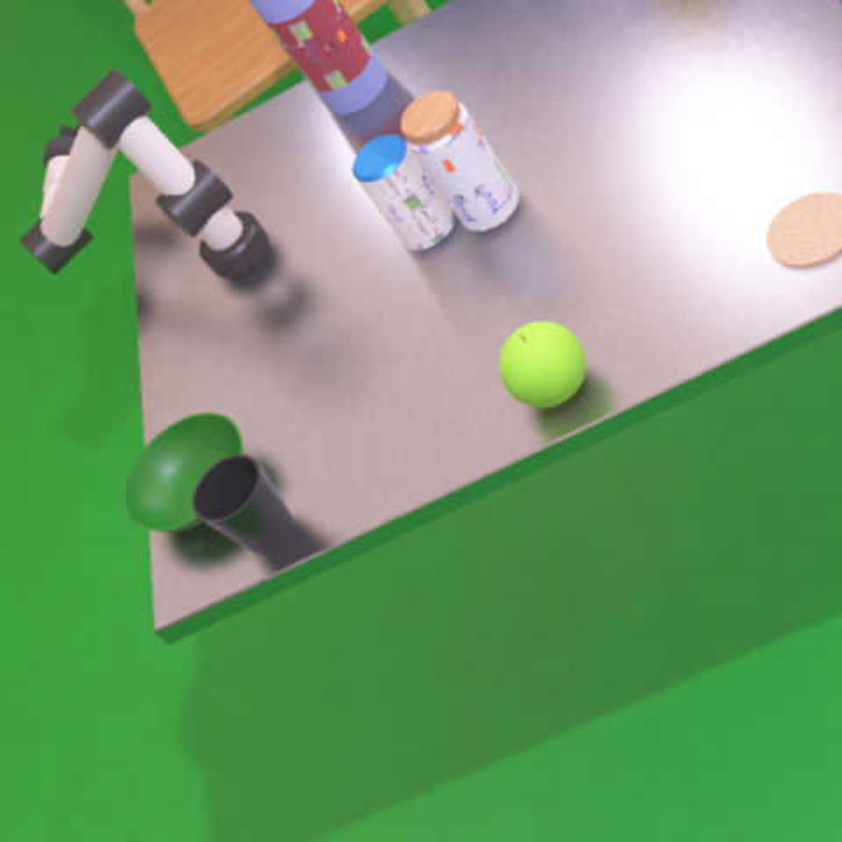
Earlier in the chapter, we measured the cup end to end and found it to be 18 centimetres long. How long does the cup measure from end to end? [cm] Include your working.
Real span ~ 18.0 cm (as stated)
Answer: 18.0 cm
